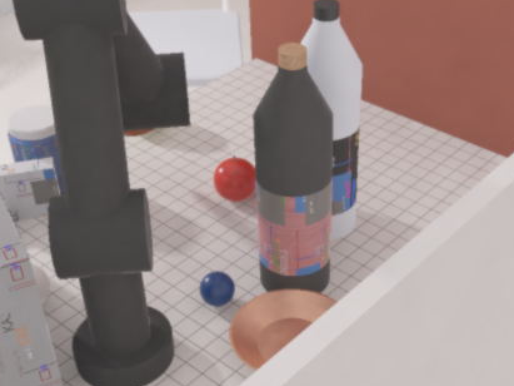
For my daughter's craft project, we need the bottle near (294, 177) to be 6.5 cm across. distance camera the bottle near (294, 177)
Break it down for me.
Physical size: about 8.4 cm
Edges: (255, 167), (332, 167)
Size in pixels = 332 - 255 = 77 px
Focal length: about 840 px
Depth = focal length * physical size / size in pixels = 840 * 8.4 / 77 = 91.6 cm
